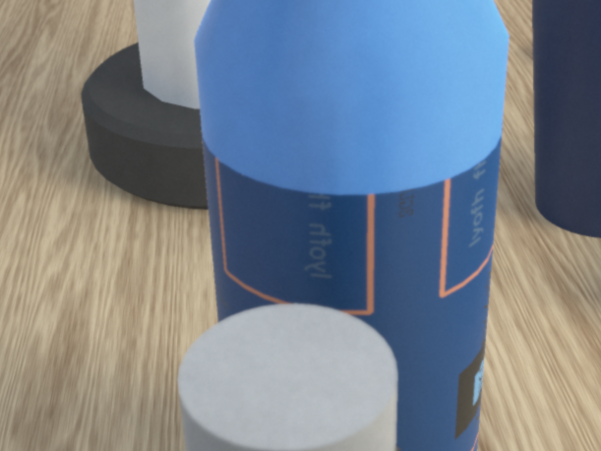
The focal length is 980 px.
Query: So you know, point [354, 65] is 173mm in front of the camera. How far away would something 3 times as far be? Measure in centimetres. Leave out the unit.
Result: 51.9
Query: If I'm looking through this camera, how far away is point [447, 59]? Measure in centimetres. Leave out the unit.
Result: 17.7
